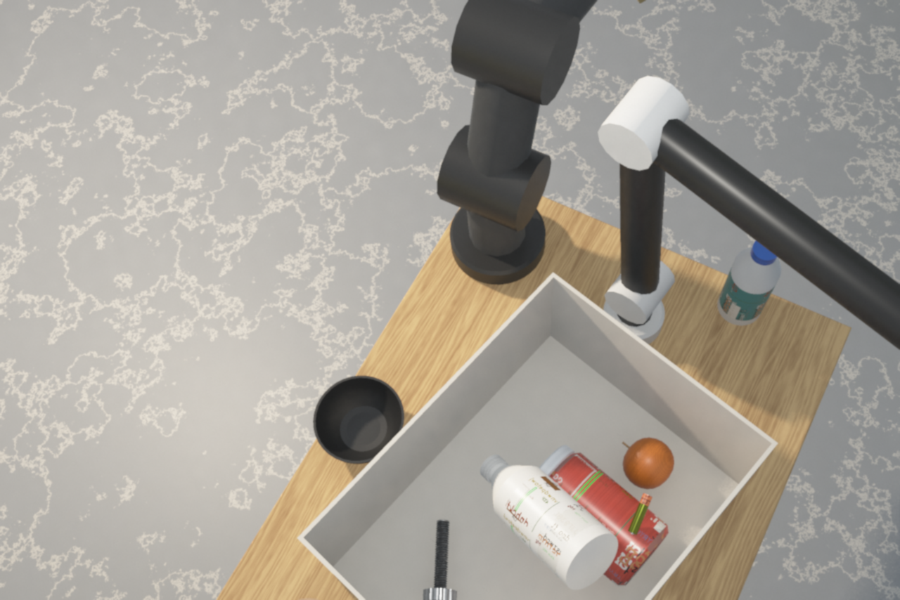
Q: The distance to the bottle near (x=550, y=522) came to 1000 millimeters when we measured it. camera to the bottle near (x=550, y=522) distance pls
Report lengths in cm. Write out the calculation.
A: Depth ≈ 100.0 cm (your figure)
So the depth is 100.0 cm.
